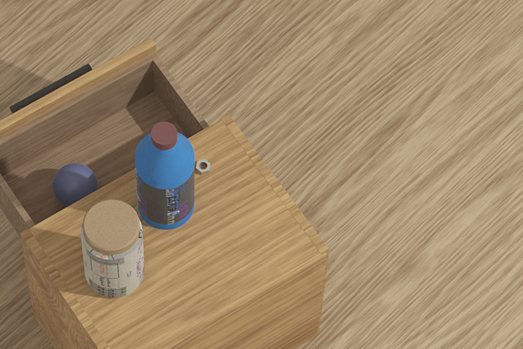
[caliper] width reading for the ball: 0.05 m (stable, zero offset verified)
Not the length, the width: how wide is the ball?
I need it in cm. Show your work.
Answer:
Actual size ≈ 5.0 cm (your figure)
Answer: 5.0 cm
